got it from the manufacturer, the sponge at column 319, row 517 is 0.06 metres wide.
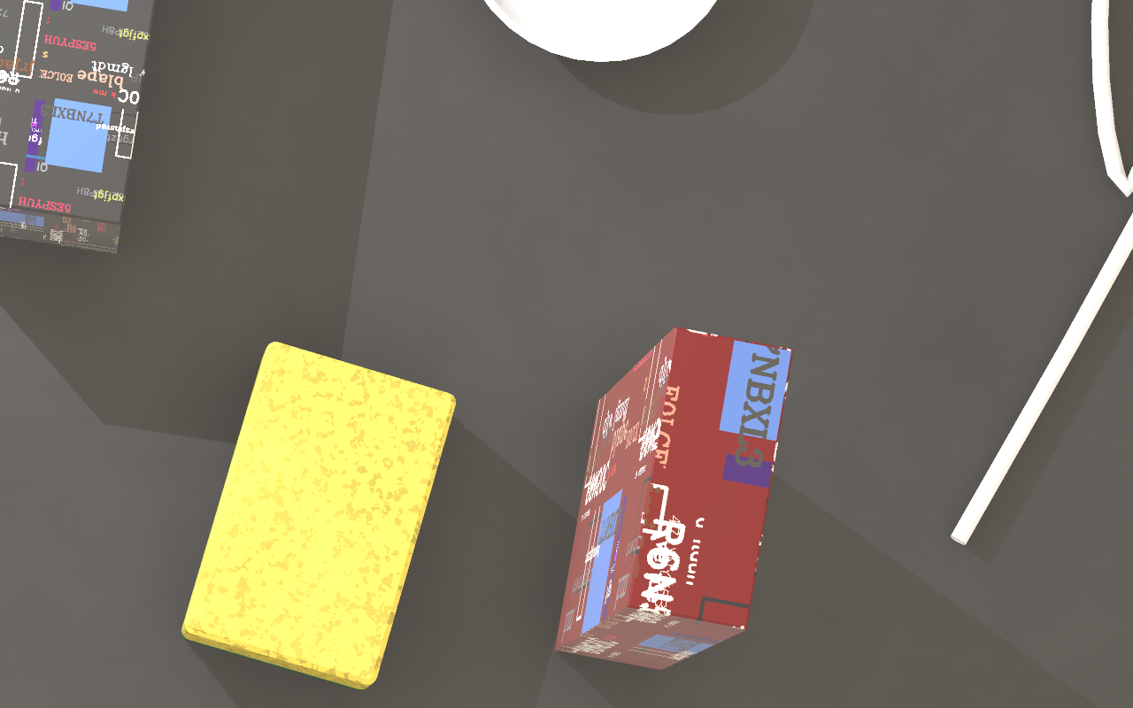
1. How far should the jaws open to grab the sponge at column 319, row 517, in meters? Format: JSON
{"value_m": 0.06}
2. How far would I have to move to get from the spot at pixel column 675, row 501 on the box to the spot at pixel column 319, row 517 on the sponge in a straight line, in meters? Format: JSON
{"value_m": 0.16}
